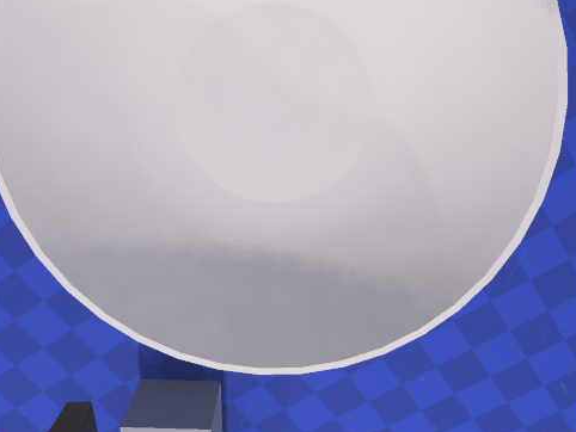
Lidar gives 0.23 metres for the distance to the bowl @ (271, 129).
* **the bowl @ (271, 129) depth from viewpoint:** 0.23 metres
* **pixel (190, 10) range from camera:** 0.21 metres
